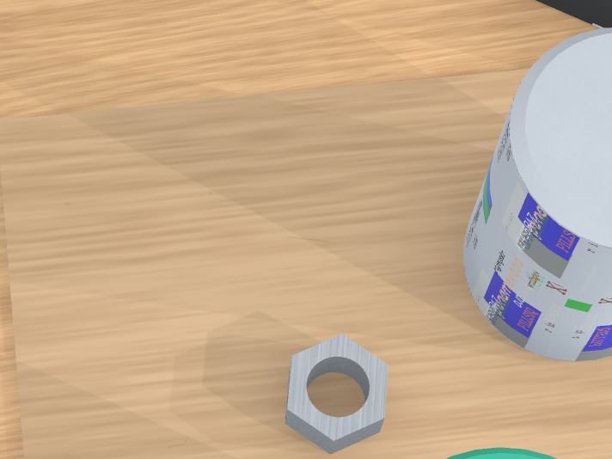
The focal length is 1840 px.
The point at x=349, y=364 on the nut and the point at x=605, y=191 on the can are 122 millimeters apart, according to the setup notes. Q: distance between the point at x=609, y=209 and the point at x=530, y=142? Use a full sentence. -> A straight line from the point at x=609, y=209 to the point at x=530, y=142 would be 31 millimeters long.
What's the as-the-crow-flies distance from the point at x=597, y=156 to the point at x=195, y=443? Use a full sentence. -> The segment joining the point at x=597, y=156 and the point at x=195, y=443 has a length of 171 millimeters.
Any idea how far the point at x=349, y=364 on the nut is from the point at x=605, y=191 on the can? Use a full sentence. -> The straight-line distance between the point at x=349, y=364 on the nut and the point at x=605, y=191 on the can is 122 millimeters.
